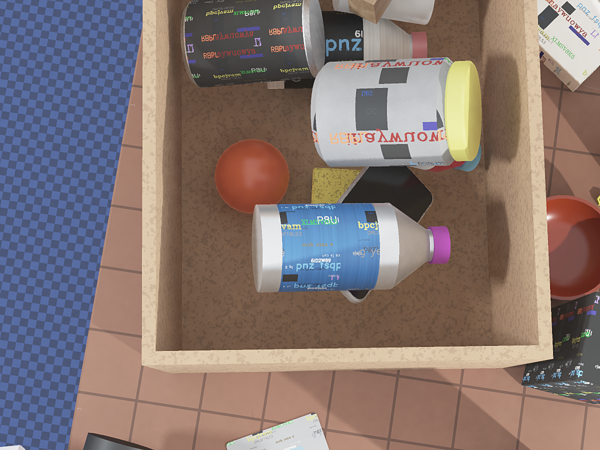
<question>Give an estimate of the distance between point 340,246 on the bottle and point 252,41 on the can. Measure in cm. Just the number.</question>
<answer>19.5</answer>
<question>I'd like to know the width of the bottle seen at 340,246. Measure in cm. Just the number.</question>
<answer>6.8</answer>
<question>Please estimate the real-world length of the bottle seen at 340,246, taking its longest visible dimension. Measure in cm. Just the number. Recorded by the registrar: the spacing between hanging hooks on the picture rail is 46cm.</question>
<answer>15.7</answer>
